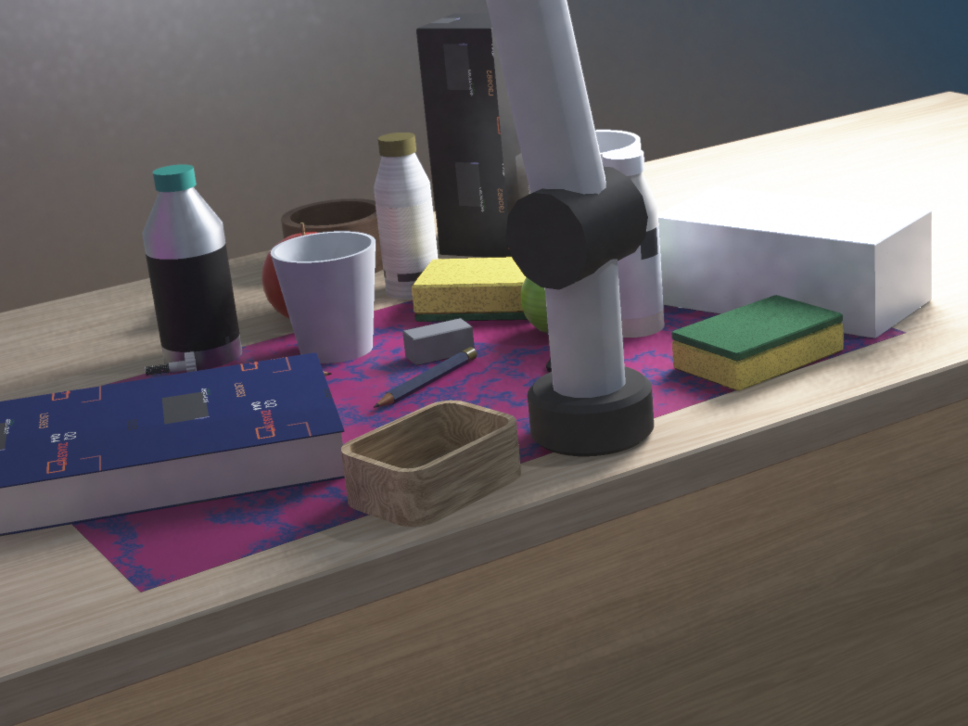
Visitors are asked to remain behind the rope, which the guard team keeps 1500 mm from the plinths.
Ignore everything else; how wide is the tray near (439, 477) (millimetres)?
Edge to edge, the tray near (439, 477) spans 111 mm.
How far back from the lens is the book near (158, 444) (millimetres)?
The camera depth at the book near (158, 444) is 1083 mm.
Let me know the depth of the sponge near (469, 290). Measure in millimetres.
The depth of the sponge near (469, 290) is 1344 mm.
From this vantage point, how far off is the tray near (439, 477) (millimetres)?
The camera sees the tray near (439, 477) at a depth of 1014 mm.
